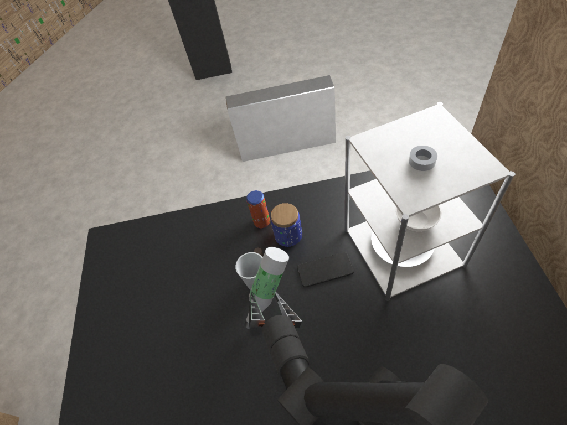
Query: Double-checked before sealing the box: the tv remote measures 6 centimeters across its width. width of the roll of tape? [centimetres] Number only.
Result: 5.5
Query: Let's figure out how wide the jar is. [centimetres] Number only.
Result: 8.1
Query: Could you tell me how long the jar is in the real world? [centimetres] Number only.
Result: 13.2
